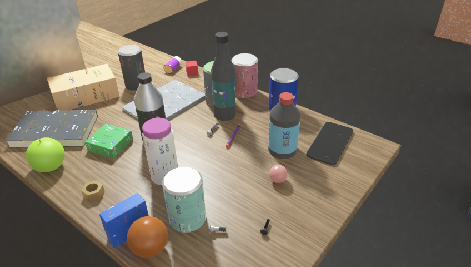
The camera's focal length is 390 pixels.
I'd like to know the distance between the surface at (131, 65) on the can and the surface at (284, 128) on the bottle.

Roughly 511 millimetres

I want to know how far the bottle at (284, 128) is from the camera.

Roughly 869 millimetres

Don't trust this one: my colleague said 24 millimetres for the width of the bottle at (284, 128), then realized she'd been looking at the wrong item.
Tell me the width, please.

Roughly 66 millimetres

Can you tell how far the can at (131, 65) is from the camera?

Roughly 1121 millimetres

